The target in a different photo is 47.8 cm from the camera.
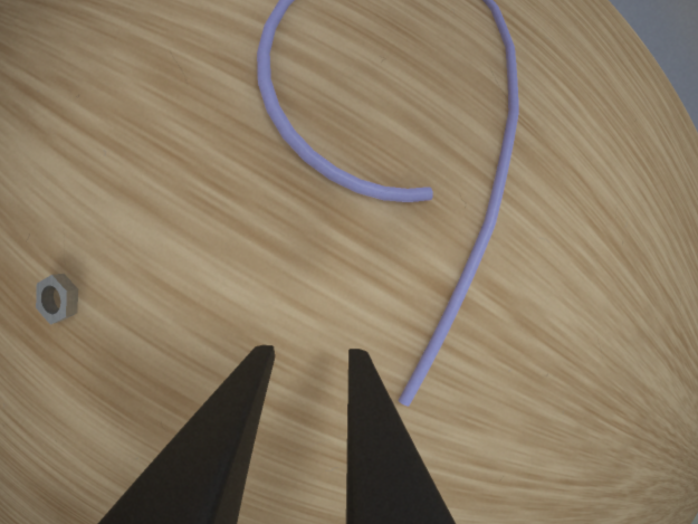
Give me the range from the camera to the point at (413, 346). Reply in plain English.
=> Estimated at 12.1 cm.
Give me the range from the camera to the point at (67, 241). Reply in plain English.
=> That's 9.2 cm.
